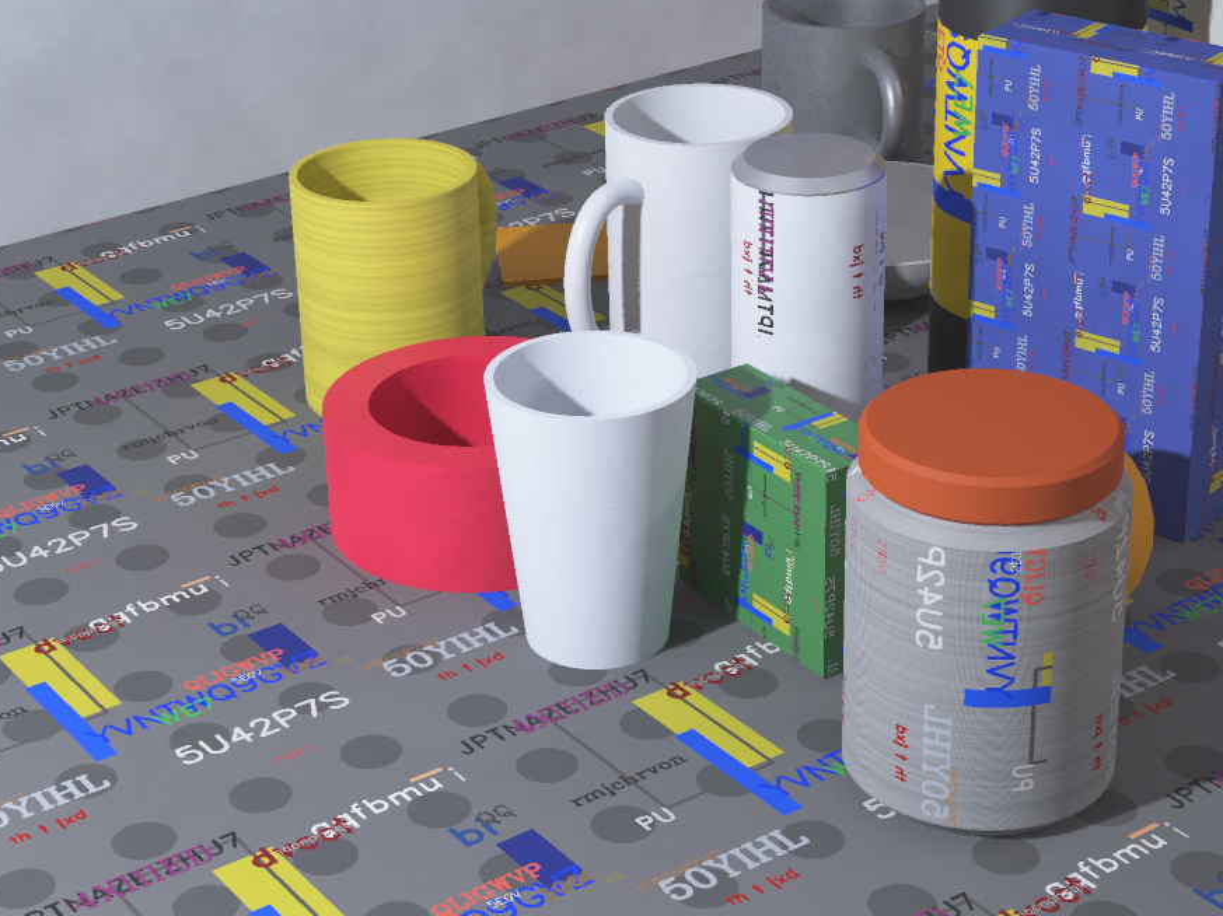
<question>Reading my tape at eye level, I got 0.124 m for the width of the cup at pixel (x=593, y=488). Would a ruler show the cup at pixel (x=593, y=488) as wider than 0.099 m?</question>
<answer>Yes</answer>
